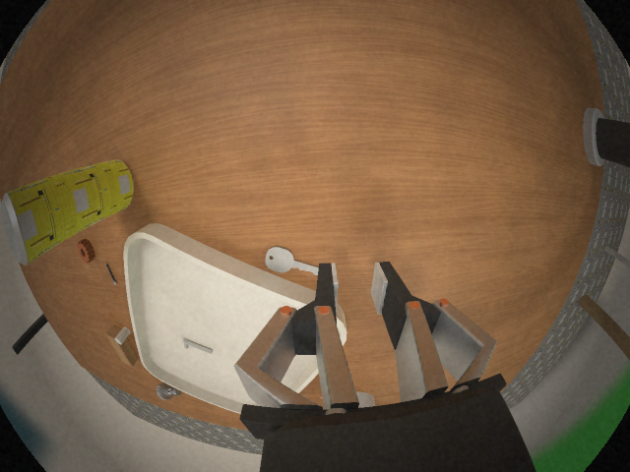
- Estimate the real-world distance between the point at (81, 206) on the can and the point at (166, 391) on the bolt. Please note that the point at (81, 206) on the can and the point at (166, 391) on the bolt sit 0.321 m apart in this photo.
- 0.321 m
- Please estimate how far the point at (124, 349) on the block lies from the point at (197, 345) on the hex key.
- 0.152 m
